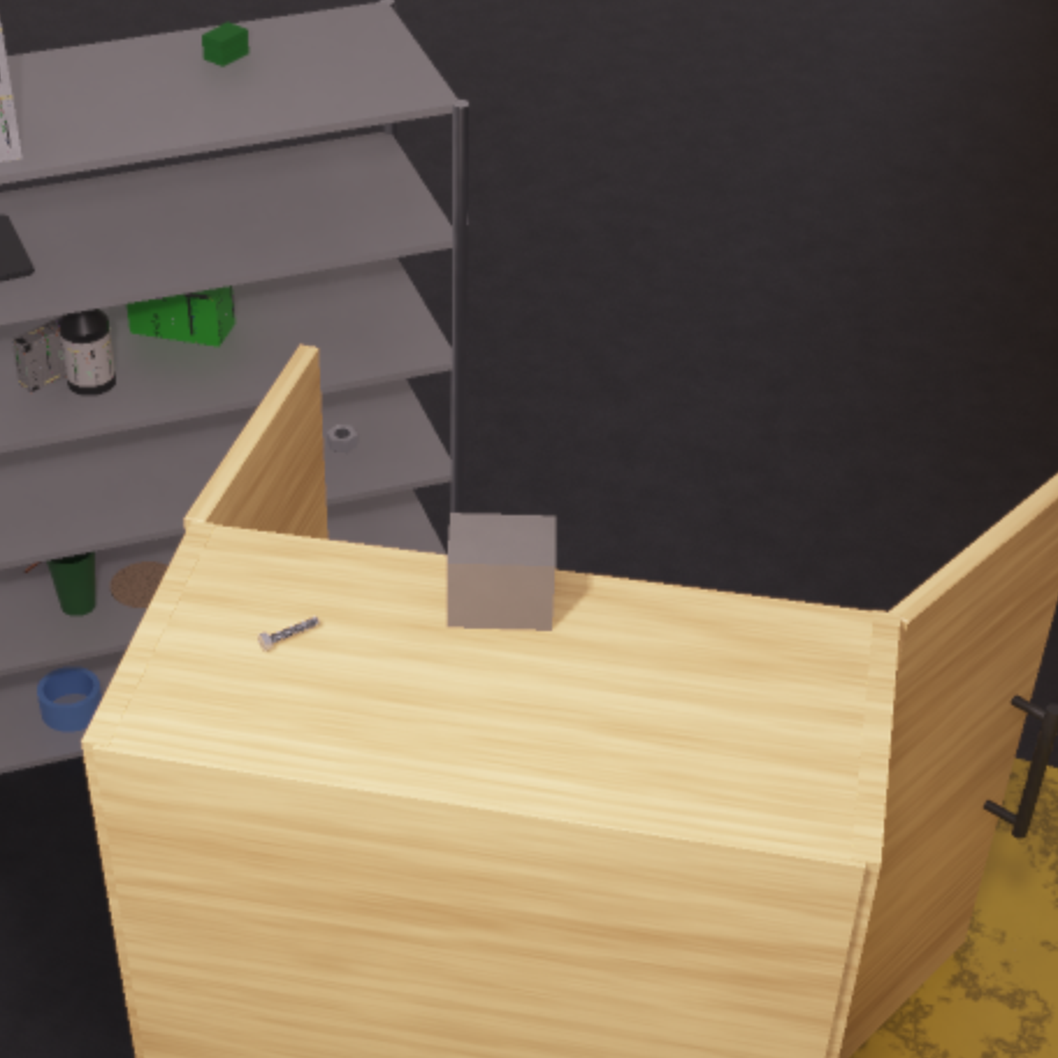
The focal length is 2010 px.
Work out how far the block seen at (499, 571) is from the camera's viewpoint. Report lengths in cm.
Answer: 115.4 centimeters
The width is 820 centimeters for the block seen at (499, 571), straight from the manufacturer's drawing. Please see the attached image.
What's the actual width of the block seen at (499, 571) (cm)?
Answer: 820 centimeters can't be right. It looks like about 6.1 centimeters.
